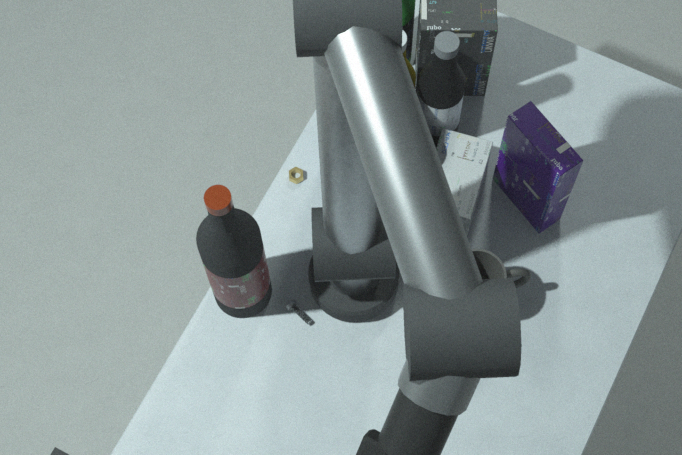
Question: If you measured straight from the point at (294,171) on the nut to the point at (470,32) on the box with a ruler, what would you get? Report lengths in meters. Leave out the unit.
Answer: 0.31

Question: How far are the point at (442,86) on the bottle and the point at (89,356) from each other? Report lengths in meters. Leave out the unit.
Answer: 1.19

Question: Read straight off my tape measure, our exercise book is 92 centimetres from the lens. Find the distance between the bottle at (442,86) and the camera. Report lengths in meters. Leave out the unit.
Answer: 1.48

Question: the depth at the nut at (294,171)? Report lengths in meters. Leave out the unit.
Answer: 1.61

